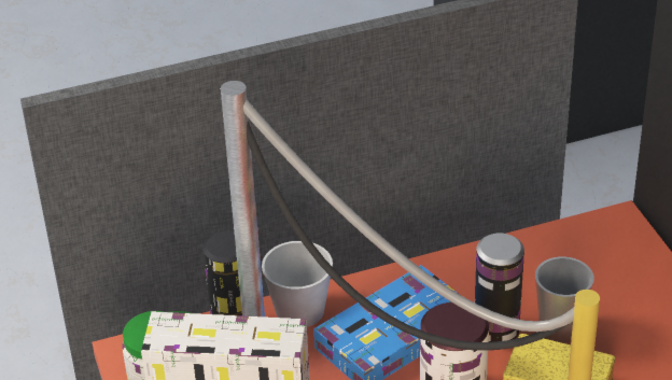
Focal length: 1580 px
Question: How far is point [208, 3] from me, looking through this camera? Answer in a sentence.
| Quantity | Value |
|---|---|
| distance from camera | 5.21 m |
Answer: It's 5.21 m.

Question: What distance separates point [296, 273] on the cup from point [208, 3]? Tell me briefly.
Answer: Straight line: 2.74 m.

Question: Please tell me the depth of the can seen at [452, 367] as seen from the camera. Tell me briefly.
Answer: Depth: 2.34 m.

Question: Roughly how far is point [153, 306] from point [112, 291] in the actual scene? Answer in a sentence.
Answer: It comes to 0.09 m.

